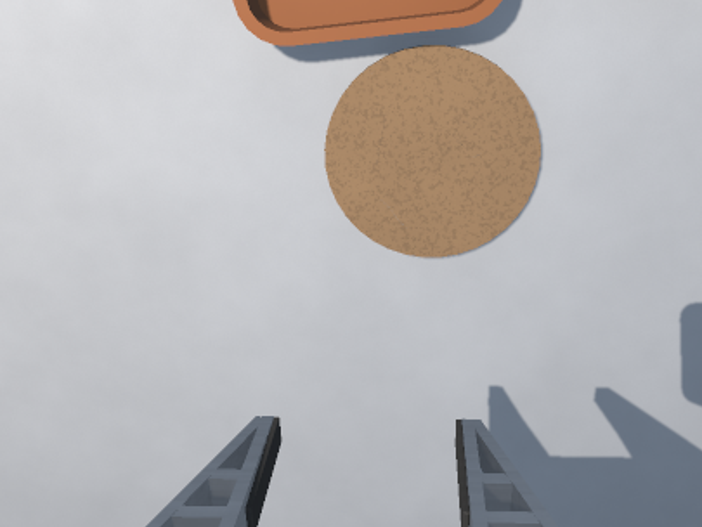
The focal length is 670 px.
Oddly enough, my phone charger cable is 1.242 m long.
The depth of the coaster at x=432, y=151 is 0.292 m.
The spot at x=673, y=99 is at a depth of 0.277 m.
